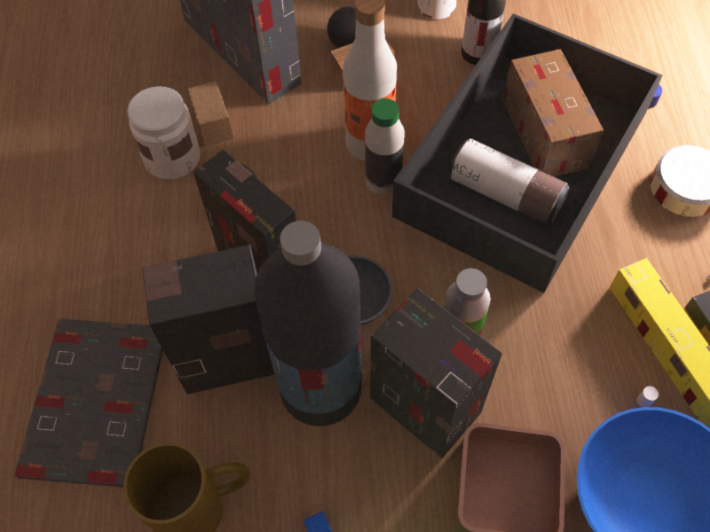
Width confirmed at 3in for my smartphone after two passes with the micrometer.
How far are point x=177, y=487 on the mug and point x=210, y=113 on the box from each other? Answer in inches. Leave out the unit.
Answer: 17.7
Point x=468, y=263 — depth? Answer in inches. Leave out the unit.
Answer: 38.3
